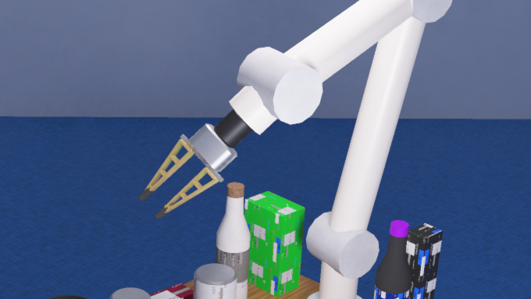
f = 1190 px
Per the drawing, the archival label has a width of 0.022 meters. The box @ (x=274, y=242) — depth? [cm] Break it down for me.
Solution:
True span ≈ 9.7 cm
Endpoints: (249, 242), (302, 246)
Span in the image = sqrt((302 - 249)^2 + (246 - 242)^2) = 53 px
Depth = focal length * true span / span in the image = 1190 * 9.7 / 53 = 217.8 cm
